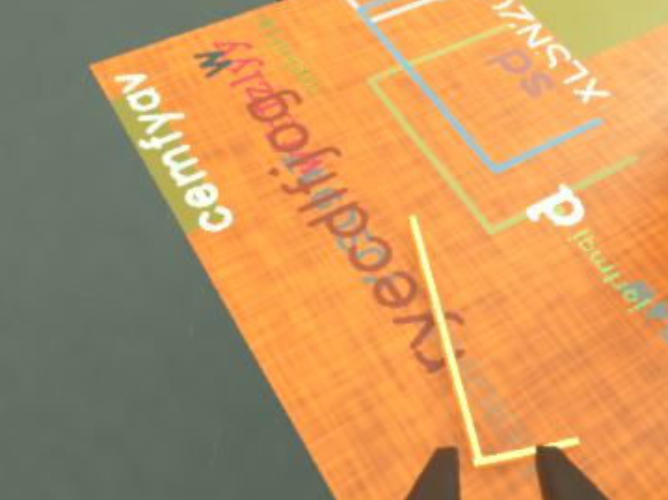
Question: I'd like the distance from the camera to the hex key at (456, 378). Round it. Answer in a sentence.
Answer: It's 21cm away.

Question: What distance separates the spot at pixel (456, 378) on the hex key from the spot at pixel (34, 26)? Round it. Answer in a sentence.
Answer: The distance is about 119cm.

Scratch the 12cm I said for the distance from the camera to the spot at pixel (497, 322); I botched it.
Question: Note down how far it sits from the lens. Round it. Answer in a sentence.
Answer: It's 22cm away.

